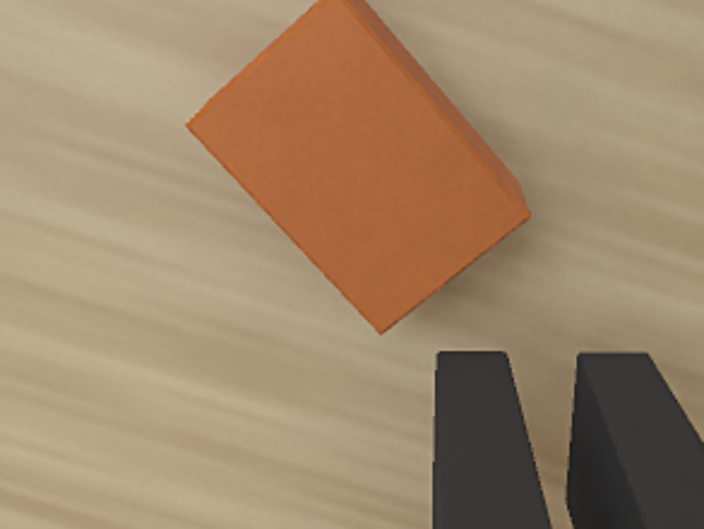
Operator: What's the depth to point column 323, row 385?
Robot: 16 centimetres
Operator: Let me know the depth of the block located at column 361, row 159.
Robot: 12.9 centimetres
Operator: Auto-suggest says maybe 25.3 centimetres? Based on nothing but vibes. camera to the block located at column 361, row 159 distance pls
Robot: 12.9 centimetres
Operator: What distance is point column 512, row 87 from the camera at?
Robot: 14.3 centimetres
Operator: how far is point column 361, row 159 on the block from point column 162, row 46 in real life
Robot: 3.5 centimetres
